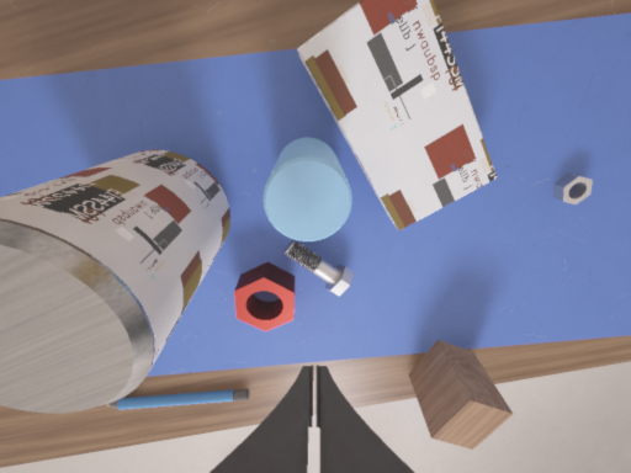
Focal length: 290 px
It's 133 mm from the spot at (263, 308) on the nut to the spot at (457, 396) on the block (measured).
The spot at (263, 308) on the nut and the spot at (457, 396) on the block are 133 mm apart.
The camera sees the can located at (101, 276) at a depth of 72 mm.
